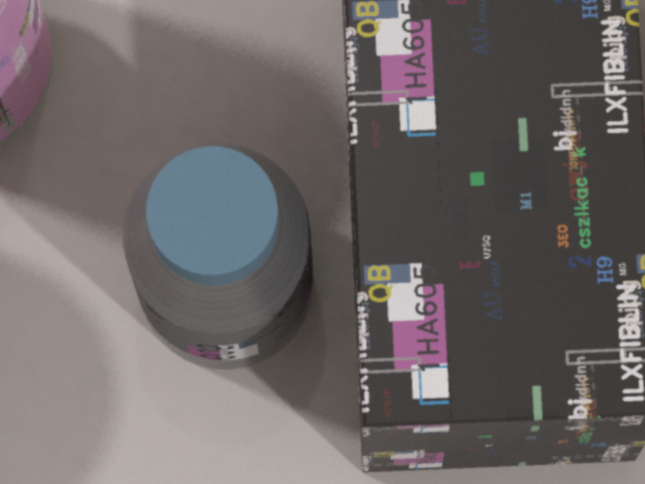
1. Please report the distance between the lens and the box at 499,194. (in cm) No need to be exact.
81
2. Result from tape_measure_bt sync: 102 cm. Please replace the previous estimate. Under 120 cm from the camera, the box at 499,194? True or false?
True.
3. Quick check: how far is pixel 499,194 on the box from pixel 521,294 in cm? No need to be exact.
3
